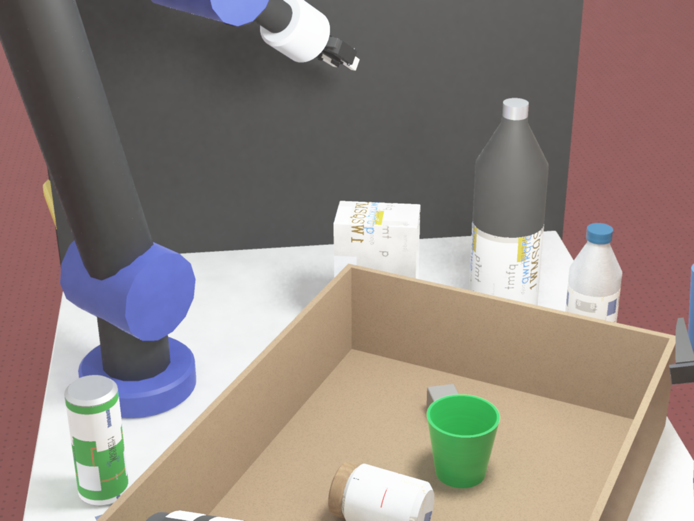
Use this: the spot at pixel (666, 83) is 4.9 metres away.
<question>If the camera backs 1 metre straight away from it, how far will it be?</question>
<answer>That would be 5.9 metres.</answer>
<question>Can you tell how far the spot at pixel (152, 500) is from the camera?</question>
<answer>The z-distance from the camera to the spot at pixel (152, 500) is 1.267 metres.</answer>
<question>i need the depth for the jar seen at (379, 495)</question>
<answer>Measured from the camera, the jar seen at (379, 495) is 1.331 metres away.</answer>
